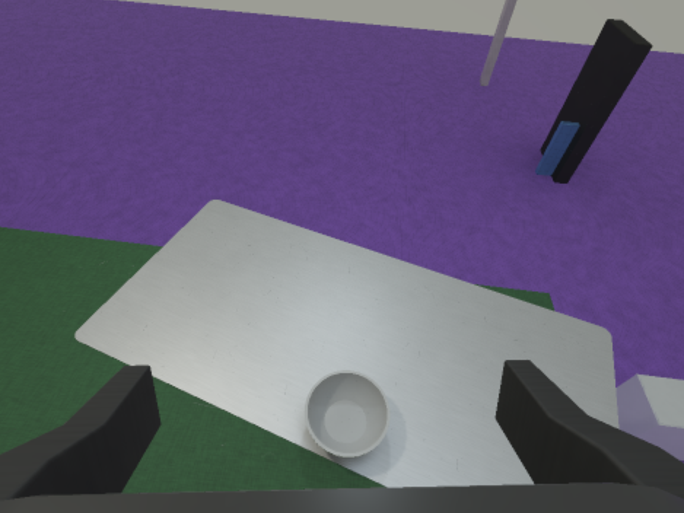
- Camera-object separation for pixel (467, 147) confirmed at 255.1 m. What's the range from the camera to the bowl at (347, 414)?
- 41.2 centimetres
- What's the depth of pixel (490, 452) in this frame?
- 39.8 centimetres
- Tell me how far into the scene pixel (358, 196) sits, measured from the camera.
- 214.1 centimetres
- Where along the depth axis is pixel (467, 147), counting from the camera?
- It looks closer to 255.1 centimetres, so I'd double-check that 255.1 m.
